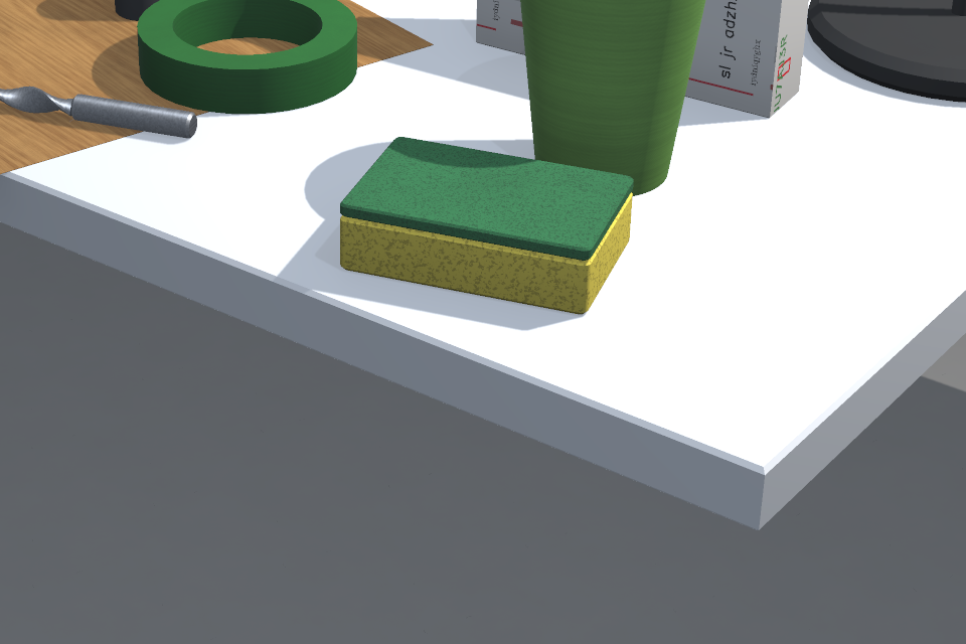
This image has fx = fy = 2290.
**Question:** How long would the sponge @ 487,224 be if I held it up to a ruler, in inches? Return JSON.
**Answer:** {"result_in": 4.9}

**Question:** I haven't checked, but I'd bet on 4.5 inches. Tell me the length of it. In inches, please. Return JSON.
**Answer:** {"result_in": 4.9}

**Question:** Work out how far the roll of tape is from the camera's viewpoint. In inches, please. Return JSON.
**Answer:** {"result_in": 44}

